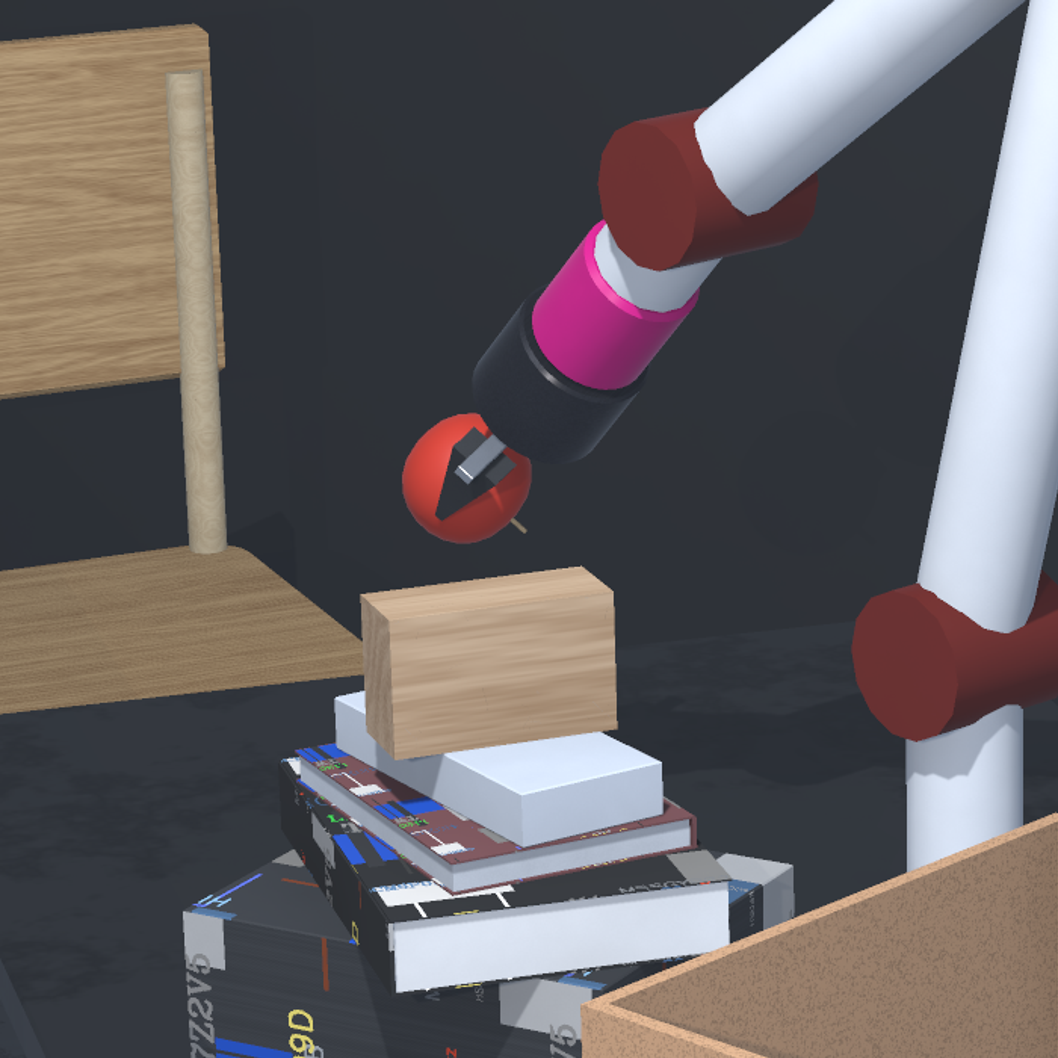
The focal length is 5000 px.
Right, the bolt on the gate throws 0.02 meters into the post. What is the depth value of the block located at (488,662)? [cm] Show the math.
Real size ~ 11.1 cm
Endpoints: (364, 678), (614, 647)
Size in the image = sqrt((614 - 364)**2 + (678 - 647)**2) = 252 px
Depth = focal length * real size / size in the image = 5000 * 11.1 / 252 = 220.2 cm
